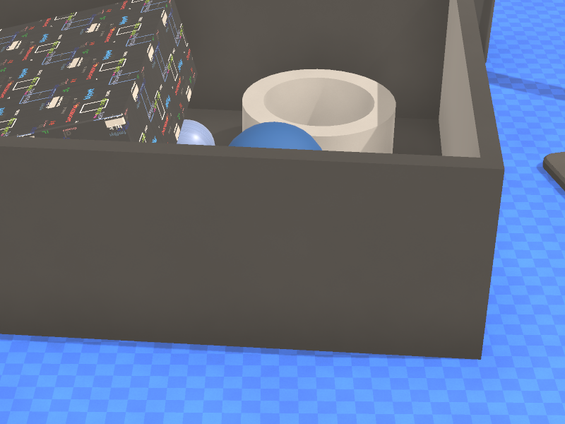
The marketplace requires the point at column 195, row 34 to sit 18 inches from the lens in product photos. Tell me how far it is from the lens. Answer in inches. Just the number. 35.4
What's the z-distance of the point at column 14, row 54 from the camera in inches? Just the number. 32.4
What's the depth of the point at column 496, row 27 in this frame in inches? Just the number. 42.8
